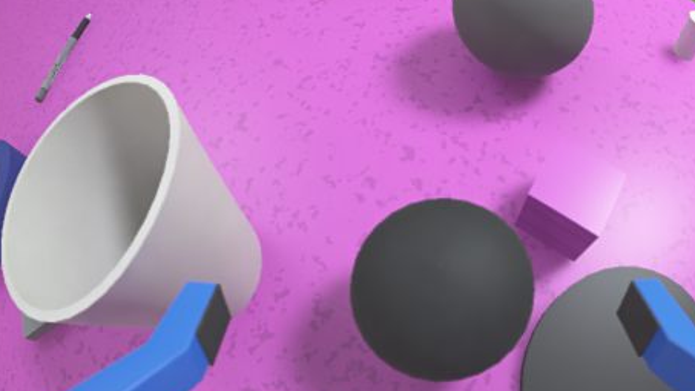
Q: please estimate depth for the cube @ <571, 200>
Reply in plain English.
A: I'd say 12cm.
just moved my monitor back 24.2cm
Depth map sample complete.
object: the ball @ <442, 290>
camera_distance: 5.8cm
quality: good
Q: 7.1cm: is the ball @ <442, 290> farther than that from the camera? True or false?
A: false
